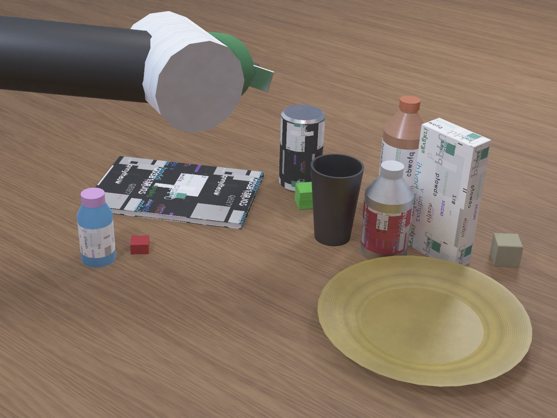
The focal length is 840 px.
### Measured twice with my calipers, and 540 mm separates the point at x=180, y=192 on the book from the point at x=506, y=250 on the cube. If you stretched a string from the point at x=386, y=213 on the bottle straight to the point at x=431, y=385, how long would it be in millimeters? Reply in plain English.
300 mm

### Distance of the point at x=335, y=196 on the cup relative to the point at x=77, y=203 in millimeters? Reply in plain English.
I get 444 mm.

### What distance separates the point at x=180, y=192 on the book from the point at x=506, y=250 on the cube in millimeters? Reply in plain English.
It's 540 mm.

